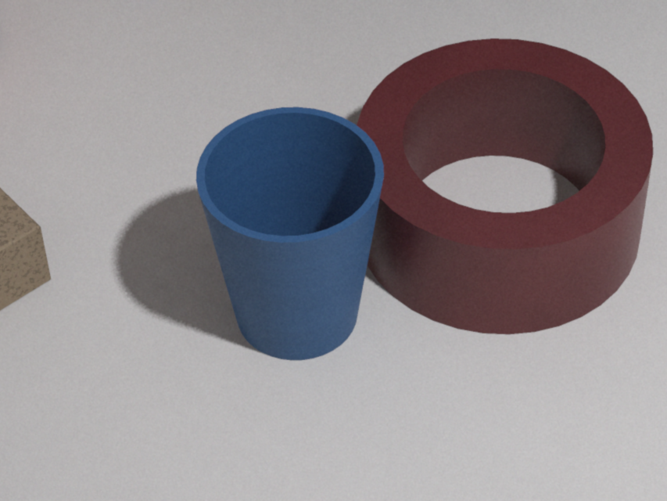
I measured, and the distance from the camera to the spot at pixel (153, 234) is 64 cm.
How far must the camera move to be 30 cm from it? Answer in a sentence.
Going by the figure you gave, it's 34 cm.
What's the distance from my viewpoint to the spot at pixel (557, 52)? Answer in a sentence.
It's 63.6 cm away.
